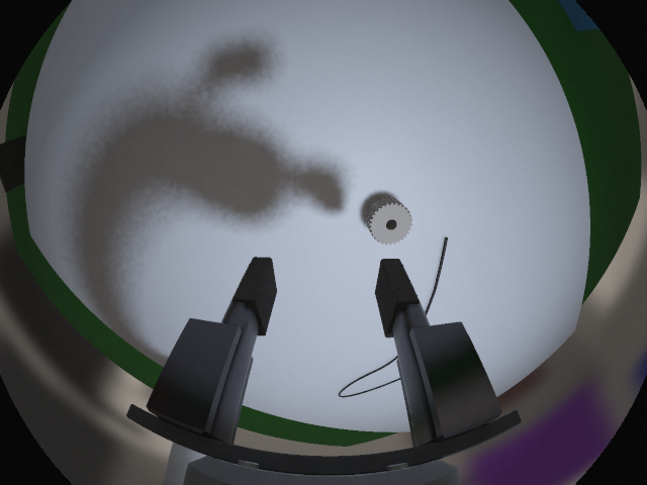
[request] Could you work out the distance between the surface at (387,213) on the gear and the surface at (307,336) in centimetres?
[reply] 19.3
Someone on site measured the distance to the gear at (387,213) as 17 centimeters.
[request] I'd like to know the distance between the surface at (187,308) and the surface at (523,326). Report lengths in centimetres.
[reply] 64.4
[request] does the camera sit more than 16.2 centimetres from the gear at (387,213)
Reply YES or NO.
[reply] YES.
